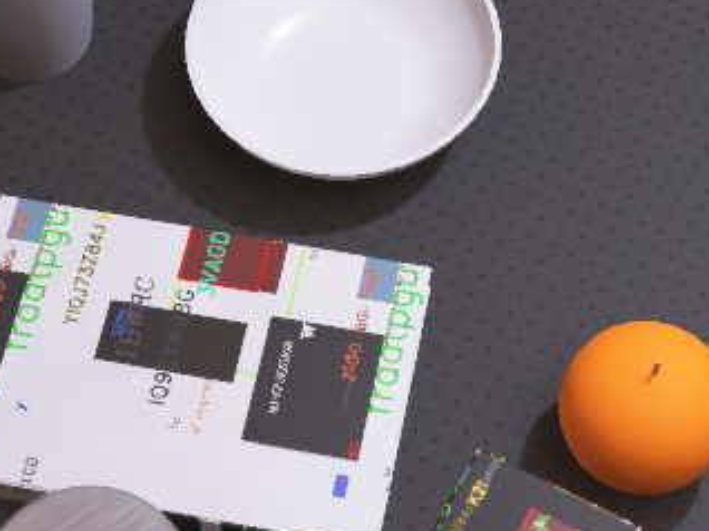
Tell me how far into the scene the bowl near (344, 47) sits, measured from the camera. ~984 millimetres
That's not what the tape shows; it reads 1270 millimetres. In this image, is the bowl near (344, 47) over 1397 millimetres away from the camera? nope
